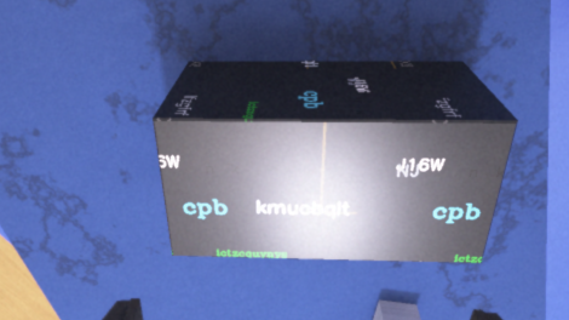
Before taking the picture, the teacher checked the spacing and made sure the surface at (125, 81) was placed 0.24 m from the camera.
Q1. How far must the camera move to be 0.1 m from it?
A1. 0.14 m

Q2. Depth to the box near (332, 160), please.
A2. ~0.18 m

